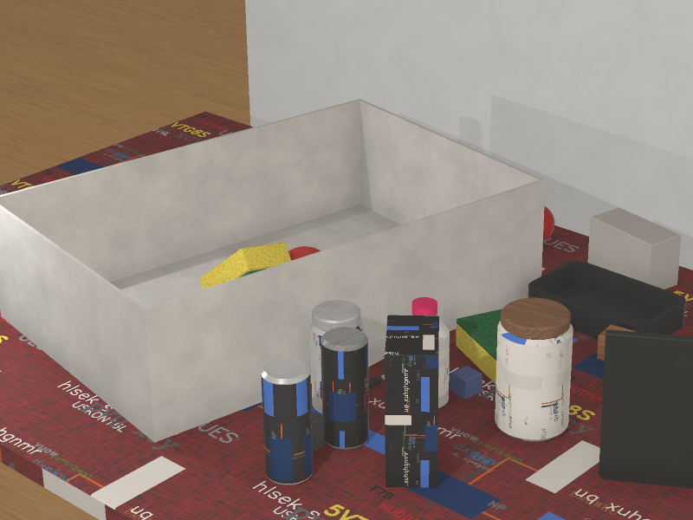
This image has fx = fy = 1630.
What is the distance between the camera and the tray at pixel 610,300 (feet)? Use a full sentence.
The camera sees the tray at pixel 610,300 at a depth of 7.1 feet.

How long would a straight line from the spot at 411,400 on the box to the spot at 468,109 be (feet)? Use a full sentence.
The Euclidean distance from the spot at 411,400 on the box to the spot at 468,109 measures 3.2 feet.

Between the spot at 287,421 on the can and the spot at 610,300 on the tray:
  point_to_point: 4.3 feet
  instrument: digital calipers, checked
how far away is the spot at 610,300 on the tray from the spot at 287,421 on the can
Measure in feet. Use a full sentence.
The straight-line distance between the spot at 287,421 on the can and the spot at 610,300 on the tray is 4.3 feet.

